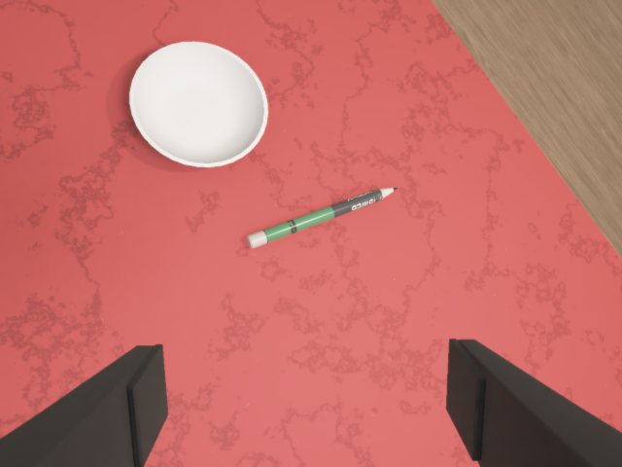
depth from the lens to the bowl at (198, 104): 0.403 meters
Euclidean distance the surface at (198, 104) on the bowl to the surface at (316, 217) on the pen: 0.132 meters
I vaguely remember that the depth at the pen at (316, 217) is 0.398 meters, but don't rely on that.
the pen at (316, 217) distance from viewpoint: 0.404 meters
